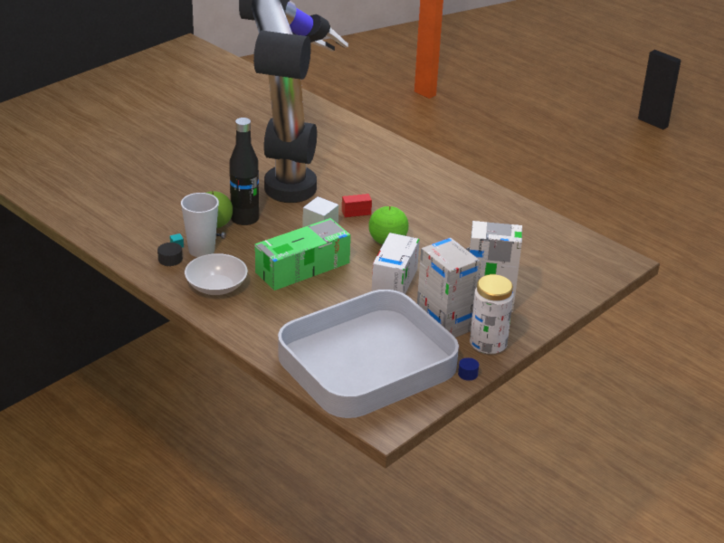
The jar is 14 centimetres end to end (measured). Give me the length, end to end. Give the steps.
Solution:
Physical span = 14.0 cm (given)
So the length is 14.0 cm.
